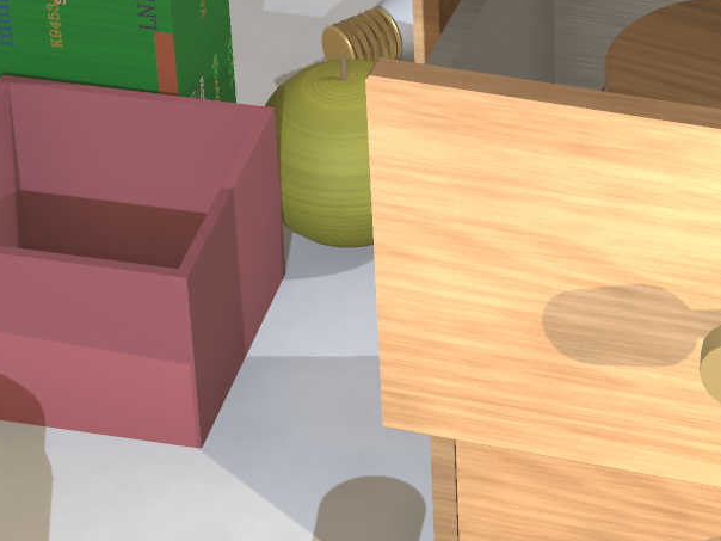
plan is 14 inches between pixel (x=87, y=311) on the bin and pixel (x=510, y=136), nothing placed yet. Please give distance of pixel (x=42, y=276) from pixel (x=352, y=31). about 10.1 inches
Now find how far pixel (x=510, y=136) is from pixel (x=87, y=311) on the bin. about 13.4 inches
